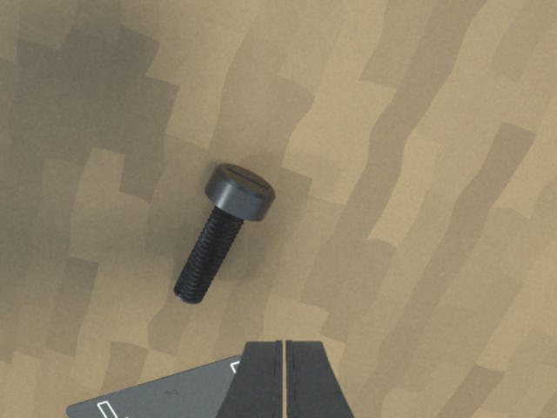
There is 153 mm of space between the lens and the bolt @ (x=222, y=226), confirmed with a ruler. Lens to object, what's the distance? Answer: 153 mm
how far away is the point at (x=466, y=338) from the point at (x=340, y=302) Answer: 55 mm
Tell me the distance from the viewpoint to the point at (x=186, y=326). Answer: 187 mm
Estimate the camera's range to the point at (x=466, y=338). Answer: 188 mm
